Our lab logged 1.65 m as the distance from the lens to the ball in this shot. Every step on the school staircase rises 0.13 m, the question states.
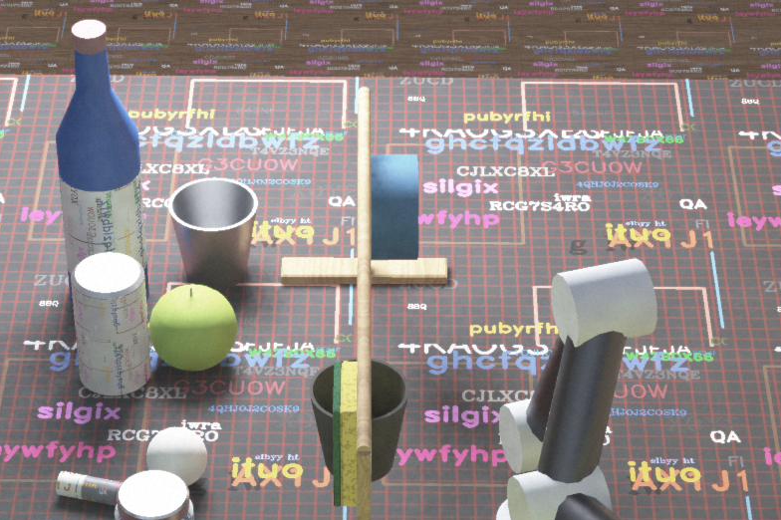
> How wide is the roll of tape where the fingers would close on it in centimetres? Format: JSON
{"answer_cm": 3}
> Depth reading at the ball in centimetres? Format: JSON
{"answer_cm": 165}
